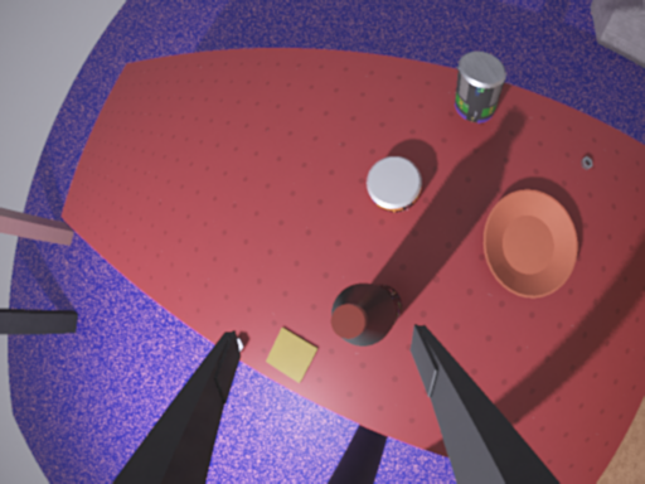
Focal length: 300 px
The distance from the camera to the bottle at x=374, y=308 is 0.282 metres.
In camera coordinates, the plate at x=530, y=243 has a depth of 0.388 metres.
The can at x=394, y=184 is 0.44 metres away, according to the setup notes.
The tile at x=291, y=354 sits 0.485 metres from the camera.
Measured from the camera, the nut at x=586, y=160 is 0.365 metres away.
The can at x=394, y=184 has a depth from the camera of 0.44 metres.
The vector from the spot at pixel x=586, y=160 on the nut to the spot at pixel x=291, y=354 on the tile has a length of 0.619 metres.
